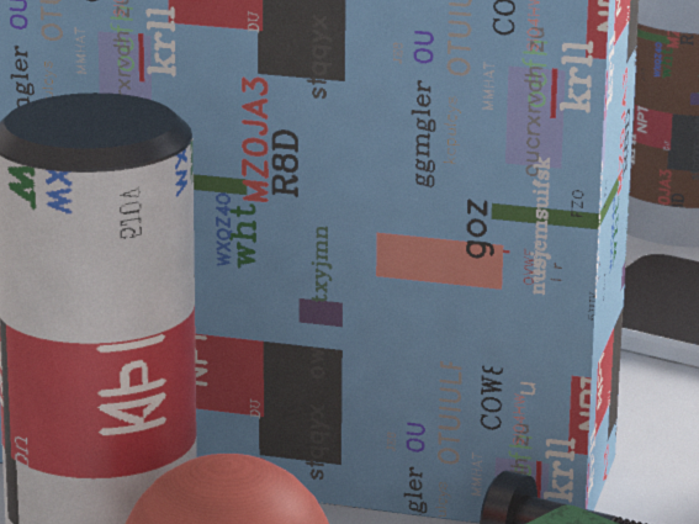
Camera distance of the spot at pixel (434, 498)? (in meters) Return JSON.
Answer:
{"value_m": 0.82}
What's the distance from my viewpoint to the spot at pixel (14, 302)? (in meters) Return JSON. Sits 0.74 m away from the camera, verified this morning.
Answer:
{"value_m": 0.74}
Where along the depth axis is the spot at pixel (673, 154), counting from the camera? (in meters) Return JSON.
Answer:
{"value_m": 1.02}
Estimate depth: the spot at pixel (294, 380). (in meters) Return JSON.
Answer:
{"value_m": 0.82}
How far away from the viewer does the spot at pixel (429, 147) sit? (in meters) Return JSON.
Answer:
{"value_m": 0.78}
